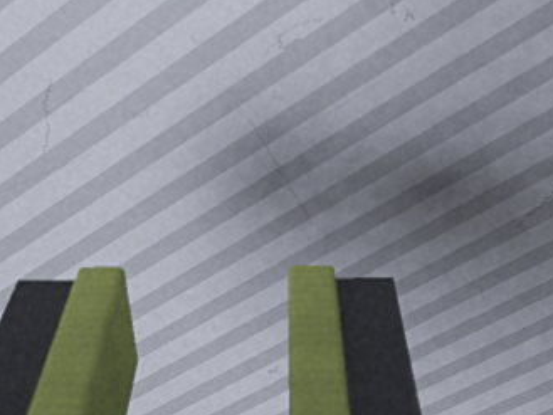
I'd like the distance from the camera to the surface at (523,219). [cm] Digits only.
17.5
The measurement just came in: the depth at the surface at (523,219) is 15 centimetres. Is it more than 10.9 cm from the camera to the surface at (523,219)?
Yes.
